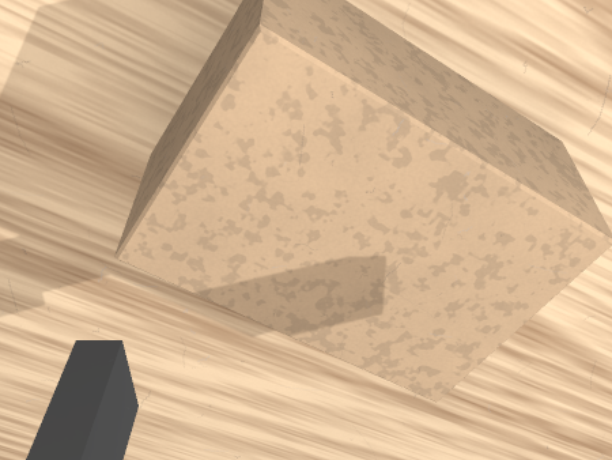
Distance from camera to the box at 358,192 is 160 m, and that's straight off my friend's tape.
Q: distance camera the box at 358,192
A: It looks closer to 158mm, so I'd double-check that 160 m.
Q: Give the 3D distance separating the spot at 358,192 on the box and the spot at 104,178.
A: 90mm
